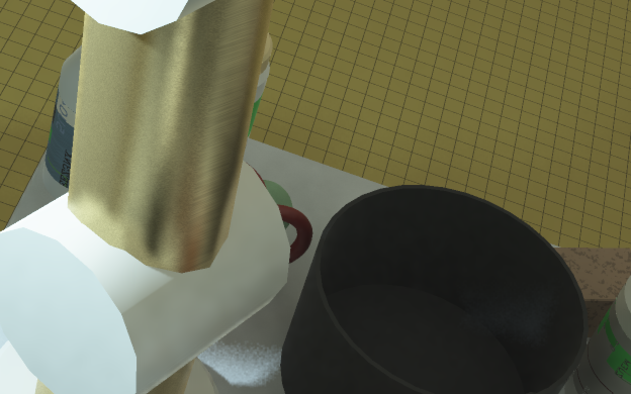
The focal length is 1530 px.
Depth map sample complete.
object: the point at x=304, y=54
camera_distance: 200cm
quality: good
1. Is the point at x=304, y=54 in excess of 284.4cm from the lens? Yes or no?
No.
